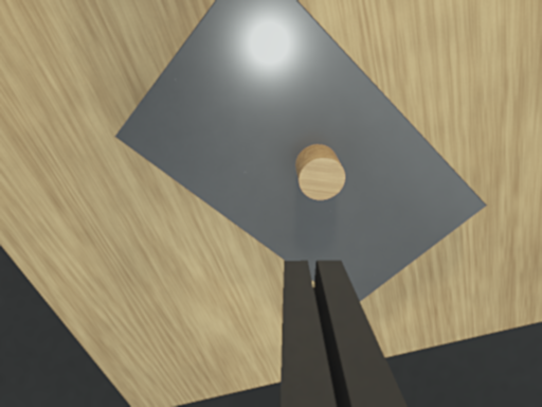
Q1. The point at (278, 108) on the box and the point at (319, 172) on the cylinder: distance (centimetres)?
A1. 4.2 cm.

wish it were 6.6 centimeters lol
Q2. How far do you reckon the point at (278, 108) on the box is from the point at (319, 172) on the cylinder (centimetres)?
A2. 4.2 cm.

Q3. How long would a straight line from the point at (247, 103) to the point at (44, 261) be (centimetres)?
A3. 20.6 cm.

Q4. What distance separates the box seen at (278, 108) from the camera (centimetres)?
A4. 20.2 cm.

